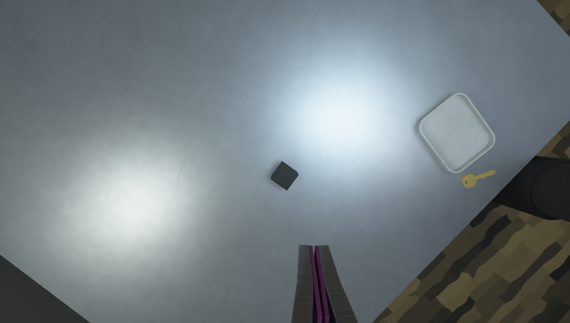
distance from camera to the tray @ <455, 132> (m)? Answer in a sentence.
The camera sees the tray @ <455, 132> at a depth of 0.418 metres.
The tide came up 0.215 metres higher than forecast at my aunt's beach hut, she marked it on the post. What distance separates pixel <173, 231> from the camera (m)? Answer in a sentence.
Pixel <173, 231> sits 0.423 metres from the camera.
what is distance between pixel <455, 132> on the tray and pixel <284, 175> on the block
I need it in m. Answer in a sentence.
The vector from pixel <455, 132> on the tray to pixel <284, 175> on the block has a length of 0.253 metres.
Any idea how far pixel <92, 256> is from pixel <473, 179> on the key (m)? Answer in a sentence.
The vector from pixel <473, 179> on the key to pixel <92, 256> has a length of 0.565 metres.
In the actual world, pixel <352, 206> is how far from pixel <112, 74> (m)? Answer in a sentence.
The segment joining pixel <352, 206> and pixel <112, 74> has a length of 0.381 metres.
